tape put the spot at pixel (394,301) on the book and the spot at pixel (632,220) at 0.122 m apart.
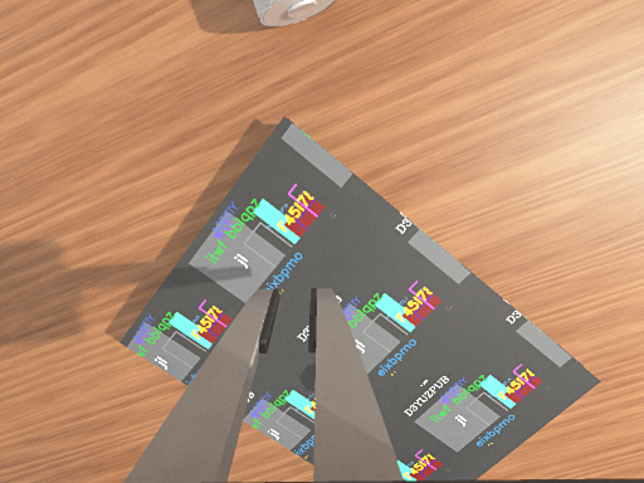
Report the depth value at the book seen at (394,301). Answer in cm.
The depth is 16.8 cm.

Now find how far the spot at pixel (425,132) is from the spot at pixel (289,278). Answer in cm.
Straight line: 9.2 cm.

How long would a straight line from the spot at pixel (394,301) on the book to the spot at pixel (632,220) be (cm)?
That's given as 12.2 cm.

